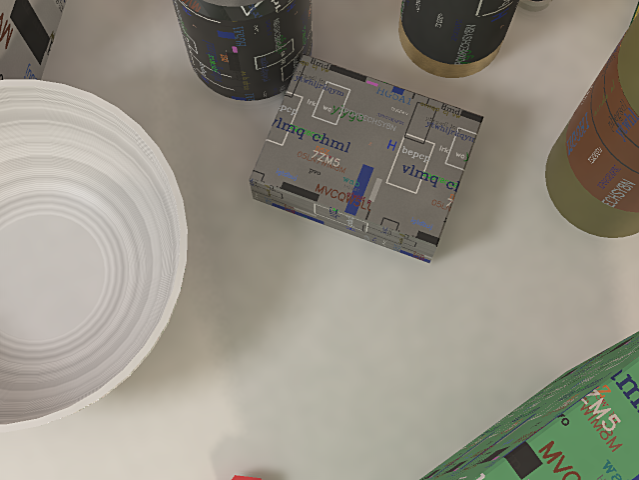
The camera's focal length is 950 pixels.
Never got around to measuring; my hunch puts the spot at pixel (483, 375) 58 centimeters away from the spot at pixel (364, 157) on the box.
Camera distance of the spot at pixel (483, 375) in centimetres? 42.7 centimeters
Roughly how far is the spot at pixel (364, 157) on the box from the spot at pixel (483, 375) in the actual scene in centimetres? 11.2 centimeters
